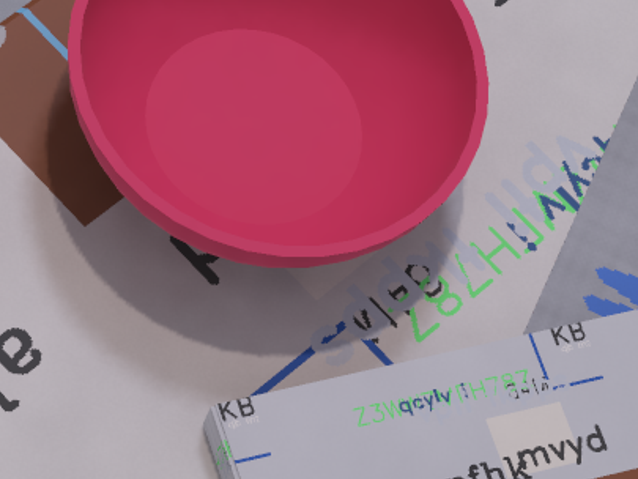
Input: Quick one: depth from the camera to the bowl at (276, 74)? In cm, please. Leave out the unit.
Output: 83.6
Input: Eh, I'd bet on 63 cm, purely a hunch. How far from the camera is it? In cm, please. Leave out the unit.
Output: 83.6
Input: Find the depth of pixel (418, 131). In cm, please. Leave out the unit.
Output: 82.6
